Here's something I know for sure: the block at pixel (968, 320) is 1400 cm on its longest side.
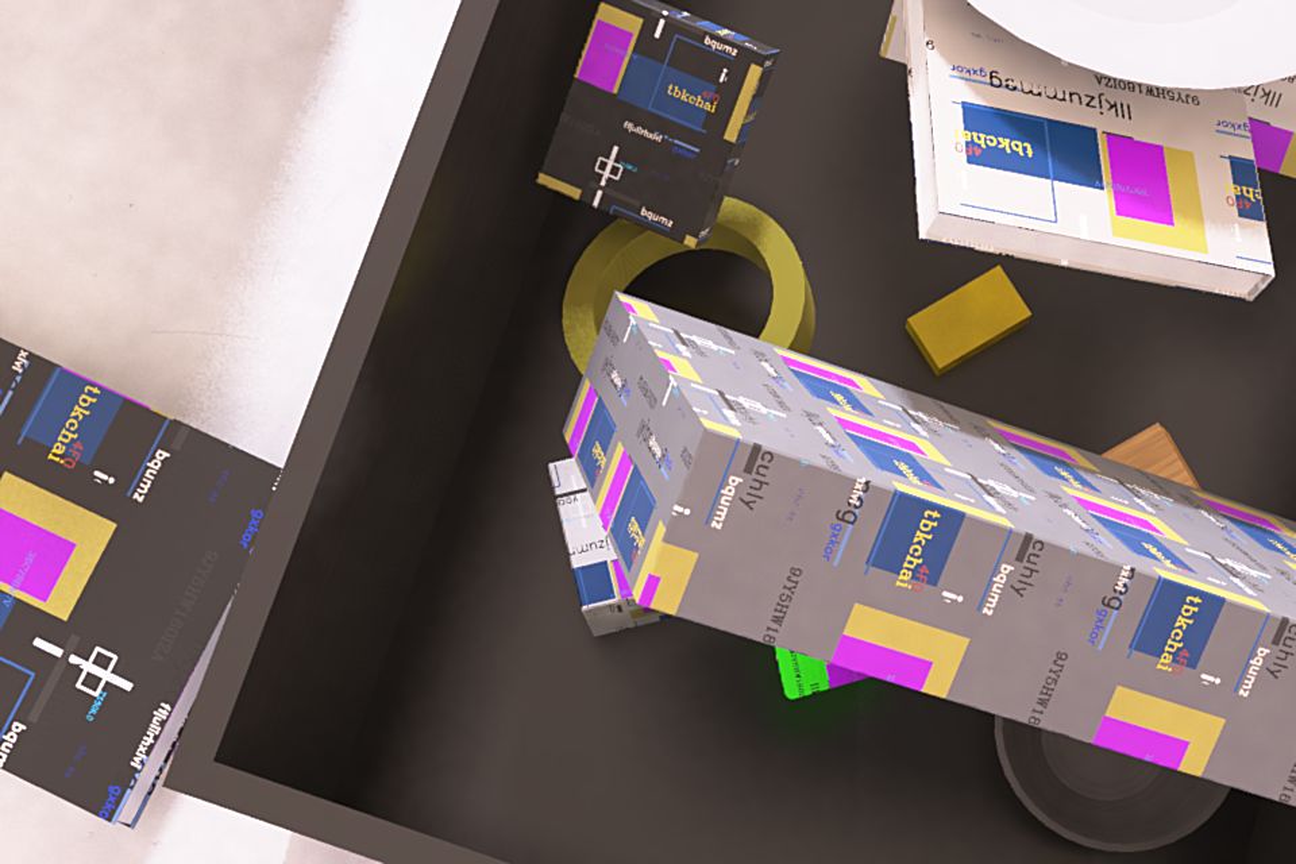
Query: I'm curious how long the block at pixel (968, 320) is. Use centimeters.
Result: It looks closer to 4.9 cm, so I'd double-check that 1400 cm.
